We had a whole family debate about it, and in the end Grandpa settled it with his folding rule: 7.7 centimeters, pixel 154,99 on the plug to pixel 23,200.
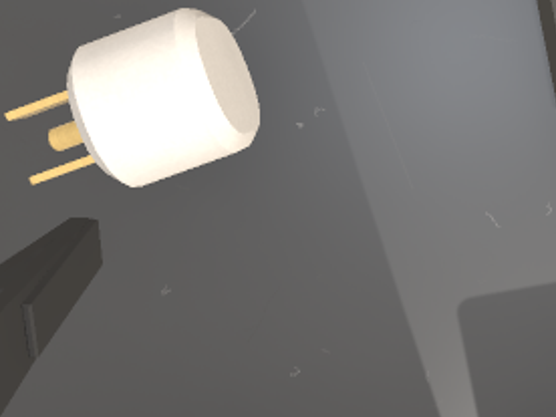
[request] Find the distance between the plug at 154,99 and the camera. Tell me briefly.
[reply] The z-distance from the camera to the plug at 154,99 is 18.1 centimeters.
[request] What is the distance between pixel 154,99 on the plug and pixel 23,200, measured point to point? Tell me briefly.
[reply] The straight-line distance between pixel 154,99 on the plug and pixel 23,200 is 7.7 centimeters.
